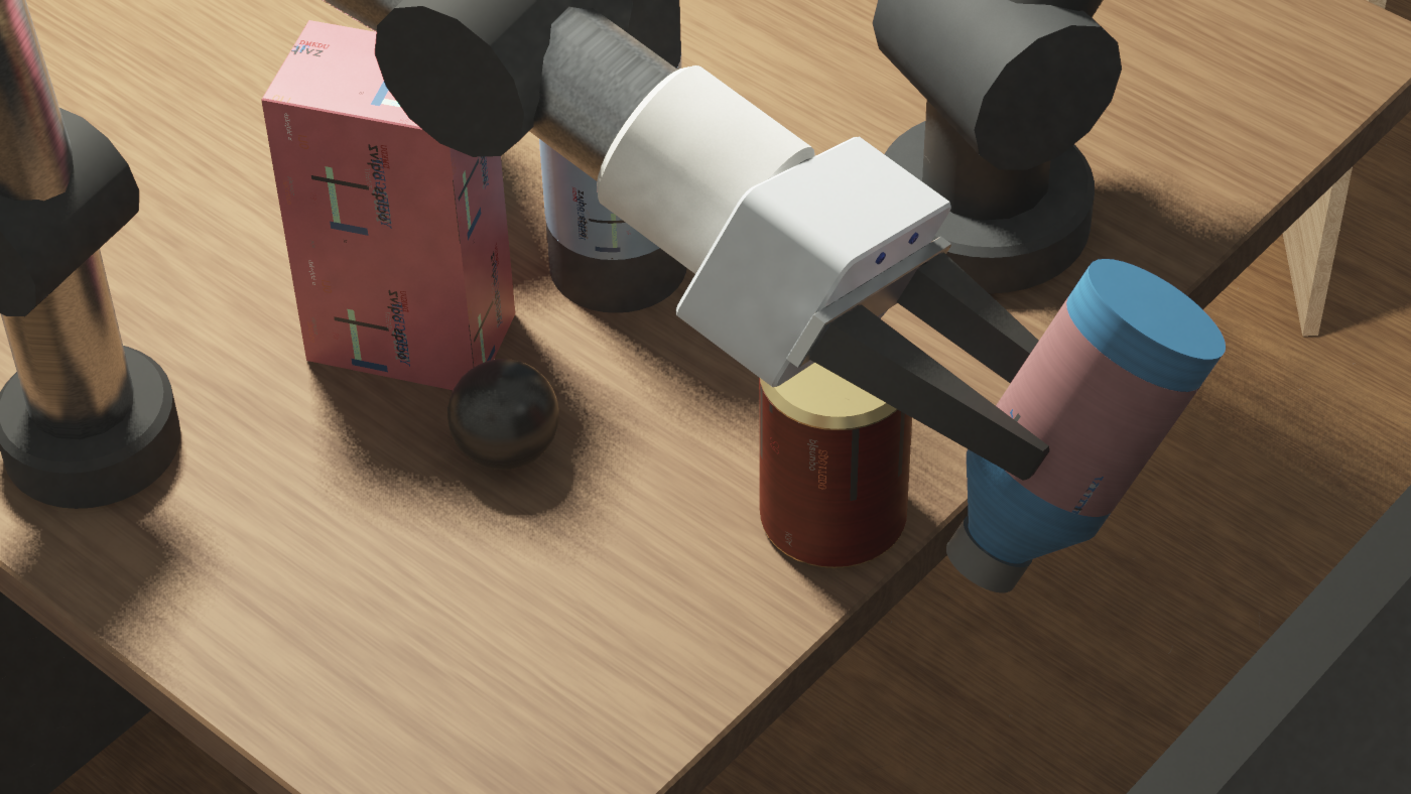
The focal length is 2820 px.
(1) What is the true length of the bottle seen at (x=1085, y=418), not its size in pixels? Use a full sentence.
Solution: The longest visible dimension of the bottle seen at (x=1085, y=418) is 13.2 cm.
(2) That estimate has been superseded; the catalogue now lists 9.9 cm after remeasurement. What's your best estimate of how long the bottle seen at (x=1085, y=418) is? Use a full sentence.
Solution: The true length of the bottle seen at (x=1085, y=418), not its pixel size, is 9.9 cm.
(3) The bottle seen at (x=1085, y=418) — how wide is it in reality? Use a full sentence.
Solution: Measured across, the bottle seen at (x=1085, y=418) comes to 4.2 cm.
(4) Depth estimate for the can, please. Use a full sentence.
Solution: The can sits 100.1 cm from the camera.
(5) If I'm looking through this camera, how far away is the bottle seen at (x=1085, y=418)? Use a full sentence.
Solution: Relative to the camera, the bottle seen at (x=1085, y=418) sits at a depth of 74.8 cm.
